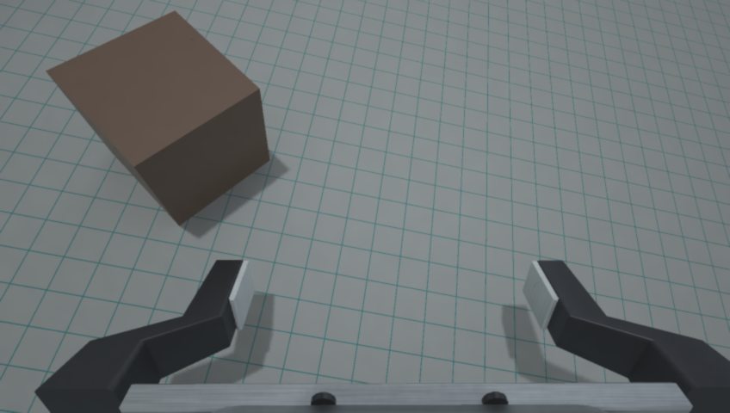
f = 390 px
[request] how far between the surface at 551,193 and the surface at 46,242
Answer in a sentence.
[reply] It's about 22 cm.
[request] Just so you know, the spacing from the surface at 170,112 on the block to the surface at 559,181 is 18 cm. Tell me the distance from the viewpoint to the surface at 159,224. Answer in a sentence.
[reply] The depth is 16 cm.
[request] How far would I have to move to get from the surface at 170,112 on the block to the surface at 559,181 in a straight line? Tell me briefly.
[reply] 18 cm
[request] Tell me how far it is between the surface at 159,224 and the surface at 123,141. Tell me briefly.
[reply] Straight line: 5 cm.
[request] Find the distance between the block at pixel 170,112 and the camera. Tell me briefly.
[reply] 13 cm.
